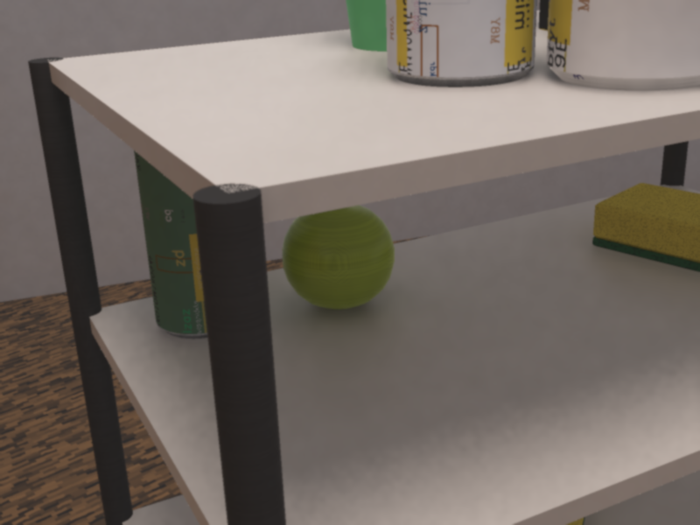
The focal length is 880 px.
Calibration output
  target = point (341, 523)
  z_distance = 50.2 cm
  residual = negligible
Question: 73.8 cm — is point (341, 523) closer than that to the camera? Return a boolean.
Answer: True

